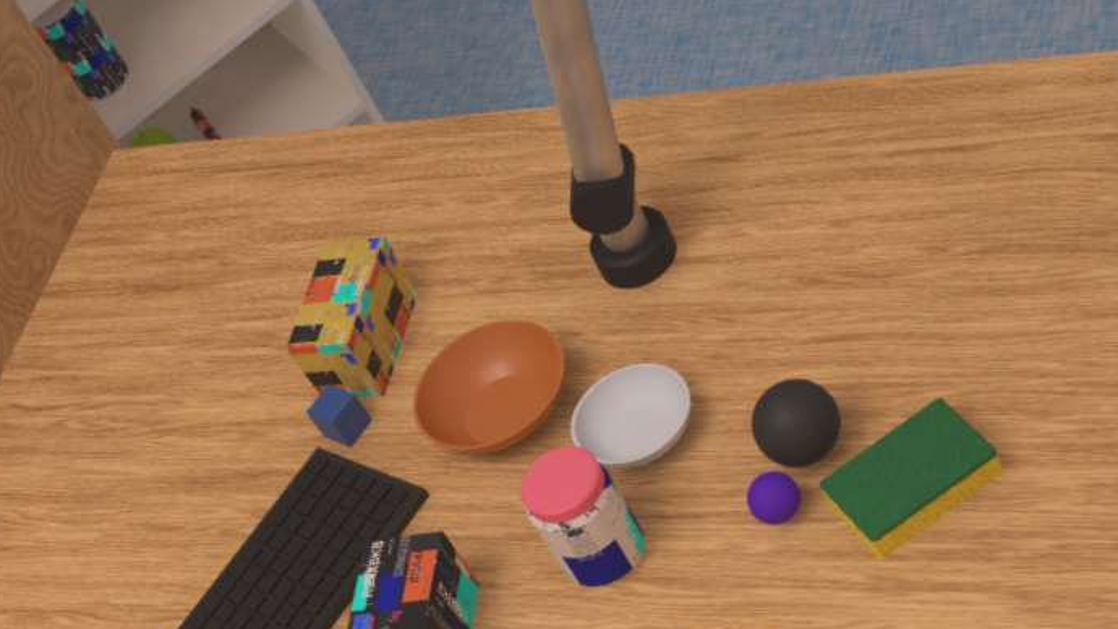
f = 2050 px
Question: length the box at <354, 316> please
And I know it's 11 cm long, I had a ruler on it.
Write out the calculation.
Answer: Physical size = 11.0 cm (as stated)
So the length is 11.0 cm.
